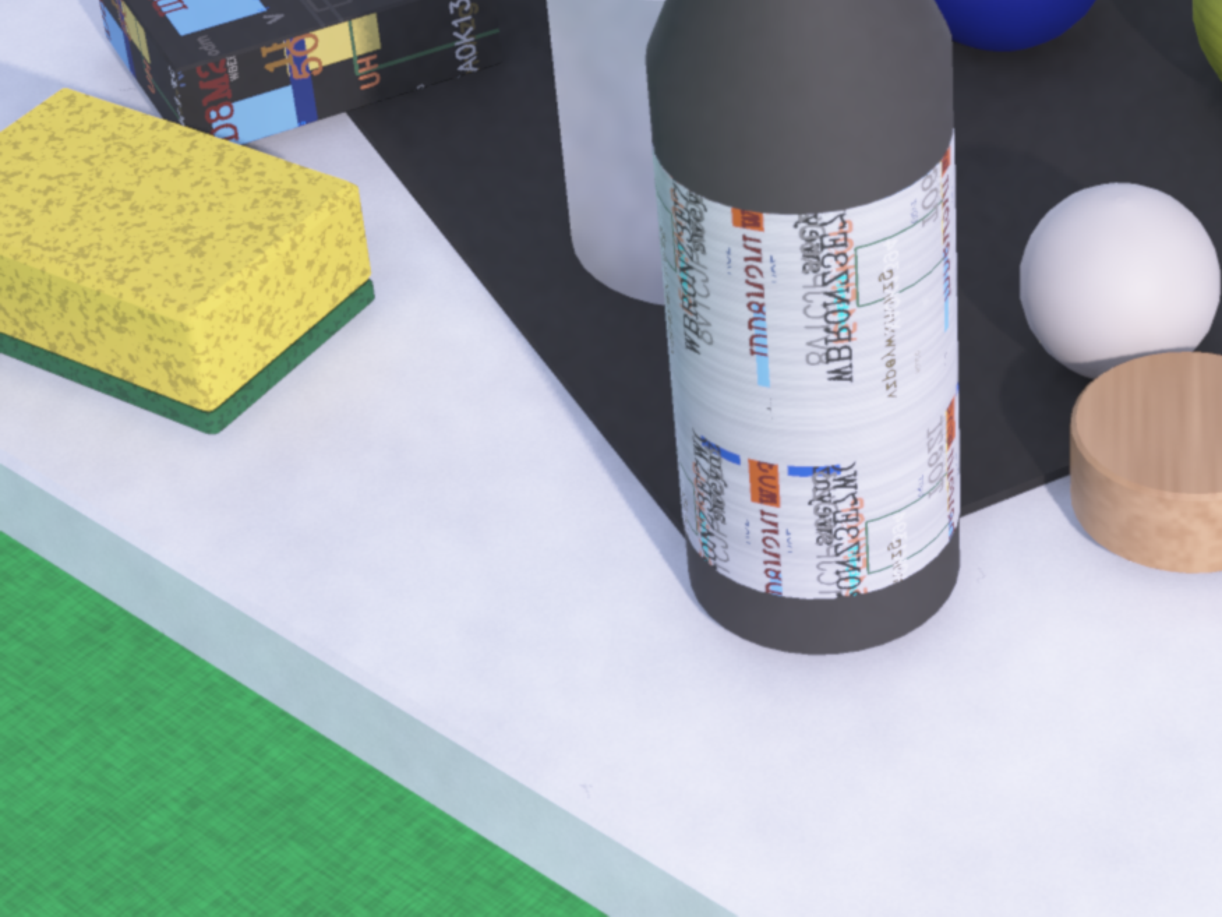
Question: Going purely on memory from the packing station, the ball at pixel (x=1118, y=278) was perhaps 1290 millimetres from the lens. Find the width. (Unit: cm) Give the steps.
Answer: Depth ≈ 64.5 cm
Endpoints: (1023, 303), (1213, 248)
Apparent size = √((1213 - 1023)² + (303 - 248)²) = 198 px
Focal length ≈ 3020 px
Real size = depth × apparent size / focal length = 64.5 × 198 / 3020 = 4.2 cm
